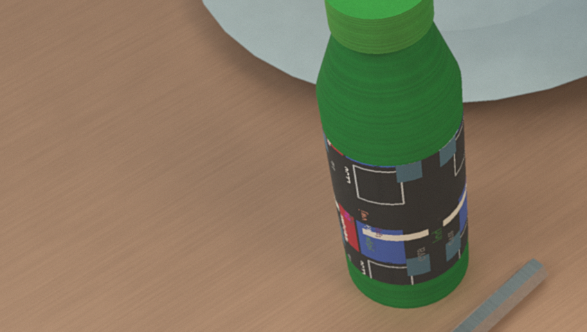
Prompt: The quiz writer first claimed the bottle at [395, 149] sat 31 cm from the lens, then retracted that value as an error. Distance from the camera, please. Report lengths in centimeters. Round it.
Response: 34 cm

